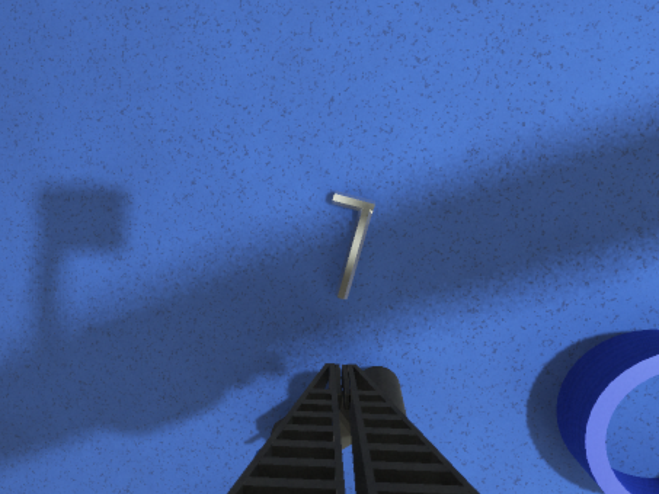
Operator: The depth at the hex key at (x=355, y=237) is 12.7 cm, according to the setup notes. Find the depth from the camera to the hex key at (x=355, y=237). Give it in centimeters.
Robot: 12.7 cm.
